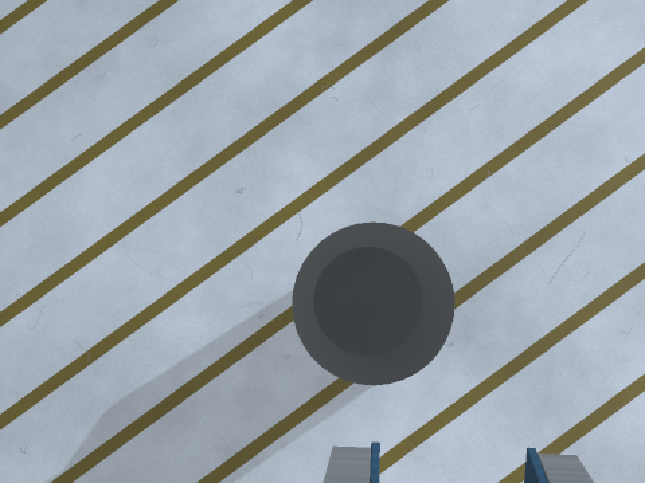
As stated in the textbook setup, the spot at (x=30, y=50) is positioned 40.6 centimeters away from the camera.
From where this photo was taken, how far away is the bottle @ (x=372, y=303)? The depth is 23.9 centimeters.
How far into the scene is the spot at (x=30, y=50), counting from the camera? Depth: 40.6 centimeters.
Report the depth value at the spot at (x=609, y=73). The camera is 37.4 centimeters from the spot at (x=609, y=73).
